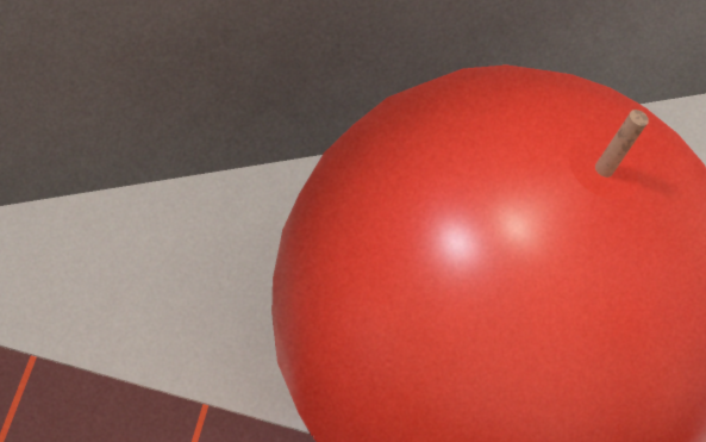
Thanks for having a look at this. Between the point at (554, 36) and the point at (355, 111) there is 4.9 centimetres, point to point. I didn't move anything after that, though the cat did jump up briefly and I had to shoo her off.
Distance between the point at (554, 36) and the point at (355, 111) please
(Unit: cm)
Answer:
4.9 centimetres
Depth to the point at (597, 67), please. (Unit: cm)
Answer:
around 39.3 centimetres
